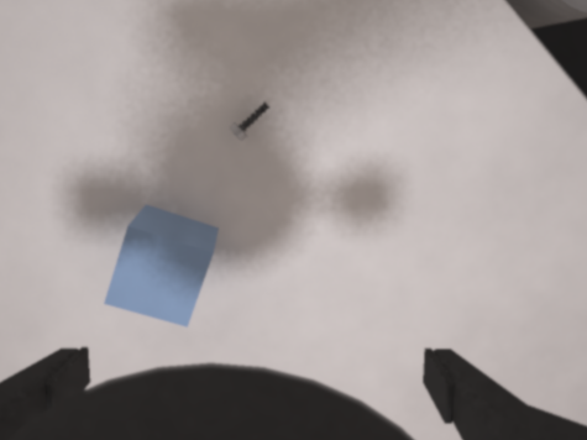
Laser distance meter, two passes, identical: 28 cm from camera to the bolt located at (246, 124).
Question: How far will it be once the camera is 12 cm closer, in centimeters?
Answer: 16 cm

